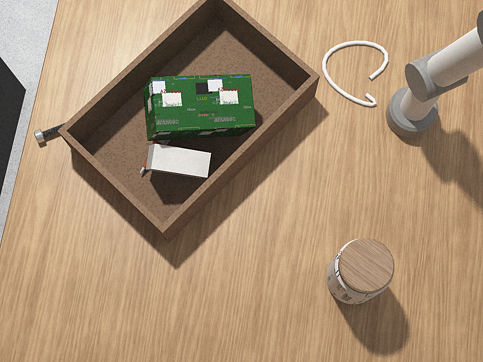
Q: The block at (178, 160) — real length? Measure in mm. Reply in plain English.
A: The span of the block at (178, 160) along its longest direction is 83 mm.
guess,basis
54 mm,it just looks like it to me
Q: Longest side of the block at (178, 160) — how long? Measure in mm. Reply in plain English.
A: The span of the block at (178, 160) along its longest direction is 83 mm.
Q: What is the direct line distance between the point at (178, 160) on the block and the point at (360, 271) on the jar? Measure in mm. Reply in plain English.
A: From the point at (178, 160) on the block to the point at (360, 271) on the jar it is 279 mm.
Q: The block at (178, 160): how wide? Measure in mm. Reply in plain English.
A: For the block at (178, 160), the width is 34 mm.
